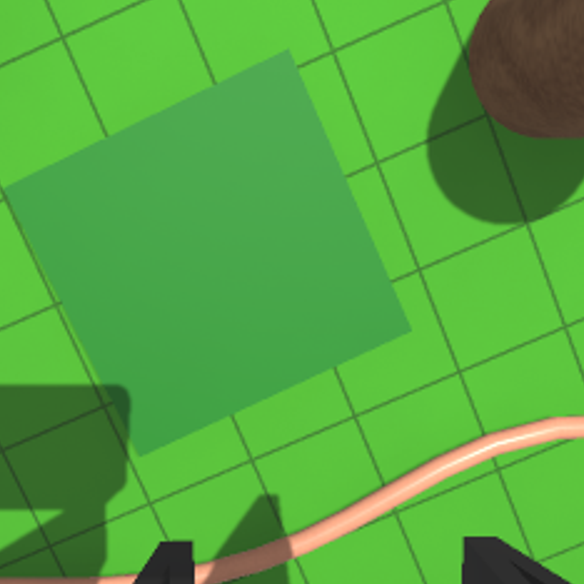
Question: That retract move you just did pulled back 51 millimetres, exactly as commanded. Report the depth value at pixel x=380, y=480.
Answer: The depth is 235 millimetres.

